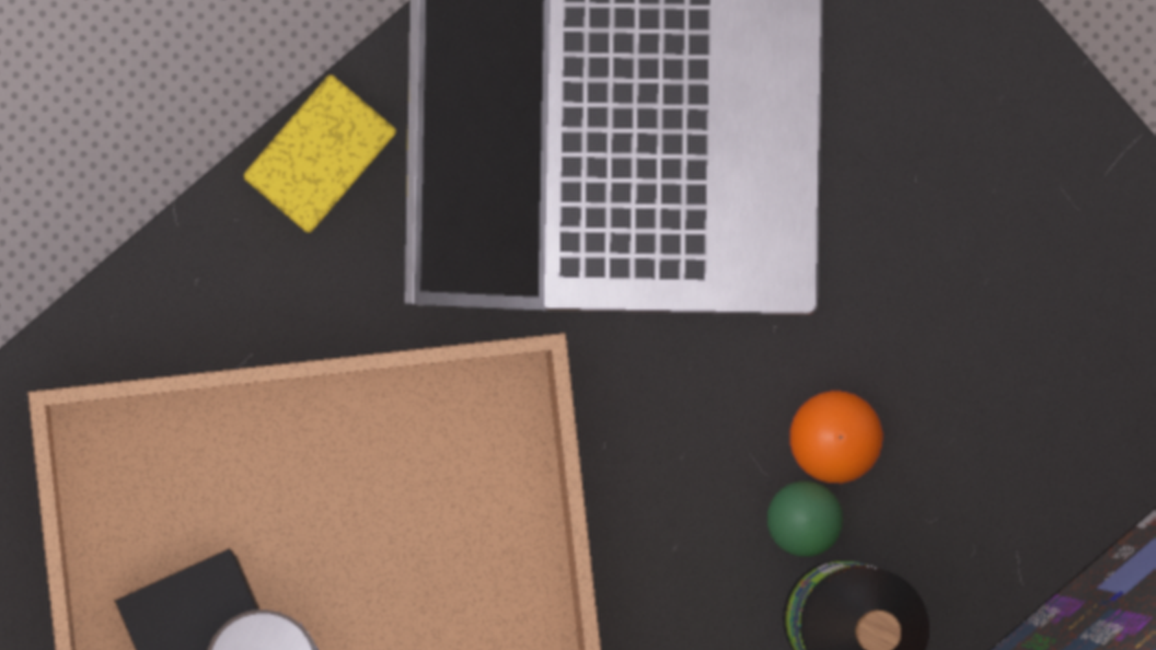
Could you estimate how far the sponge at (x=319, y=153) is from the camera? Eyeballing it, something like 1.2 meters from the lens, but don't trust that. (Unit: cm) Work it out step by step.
Actual size ≈ 6.7 cm
Endpoints: (286, 125), (353, 182)
Size in the image = sqrt((353 - 286)^2 + (182 - 125)^2) = 88 px
Focal length ≈ 6500 px
Distance from the camera = focal length * actual size / size in the image = 6500 * 6.7 / 88 = 494.9 cm
